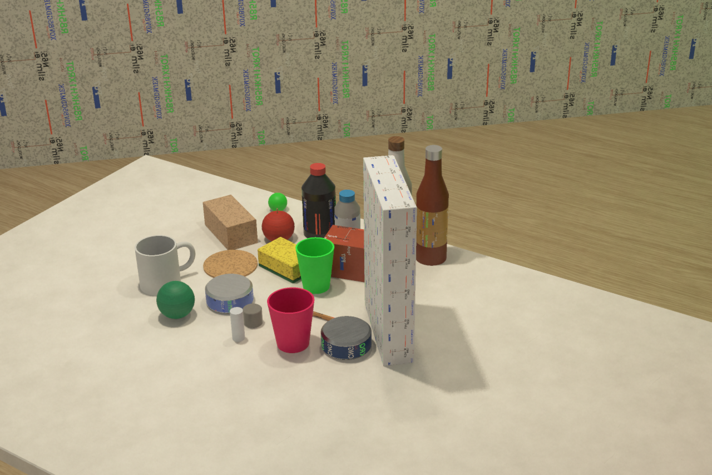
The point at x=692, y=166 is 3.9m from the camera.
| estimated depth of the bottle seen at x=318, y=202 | 1.82m |
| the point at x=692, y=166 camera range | 3.9m |
